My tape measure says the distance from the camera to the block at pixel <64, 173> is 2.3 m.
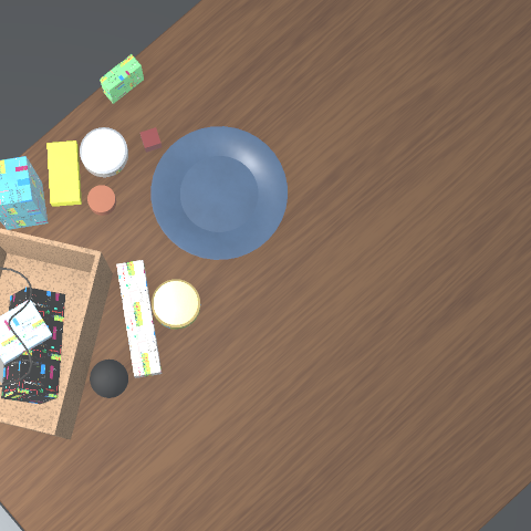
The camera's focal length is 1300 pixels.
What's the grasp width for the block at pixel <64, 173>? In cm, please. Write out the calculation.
Depth ≈ 230.0 cm (as stated)
Opposite edges: (49, 174), (79, 172)
Size in pixels = √((79 - 49)² + (174 - 172)²) = 30 px
Physical size = depth × size in pixels / focal length = 230.0 × 30 / 1300 = 5.3 cm
